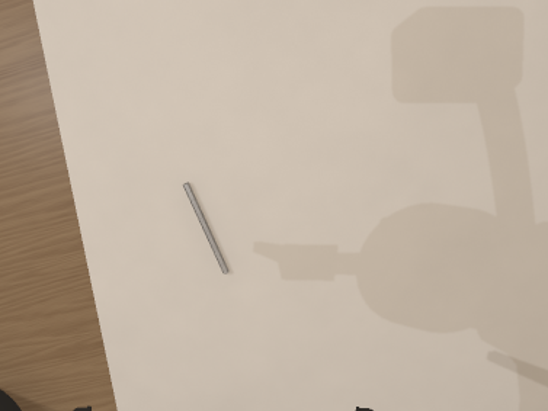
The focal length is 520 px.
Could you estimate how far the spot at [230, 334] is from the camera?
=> 31.3 centimeters
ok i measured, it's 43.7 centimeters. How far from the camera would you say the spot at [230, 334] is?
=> 43.7 centimeters
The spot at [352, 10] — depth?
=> 39 centimeters
